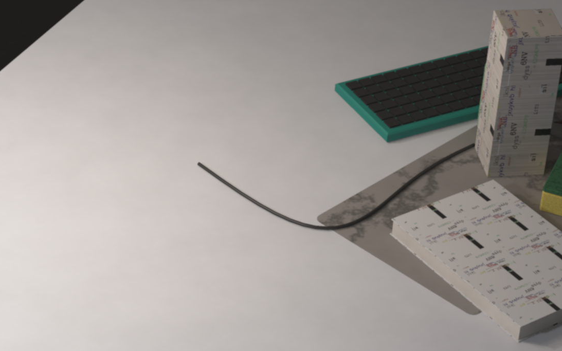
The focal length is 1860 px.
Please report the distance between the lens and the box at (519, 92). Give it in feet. 7.2 ft.
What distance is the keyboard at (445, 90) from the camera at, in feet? That's 7.8 ft.
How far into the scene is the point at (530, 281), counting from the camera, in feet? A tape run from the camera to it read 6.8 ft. 6.8 ft from the camera.
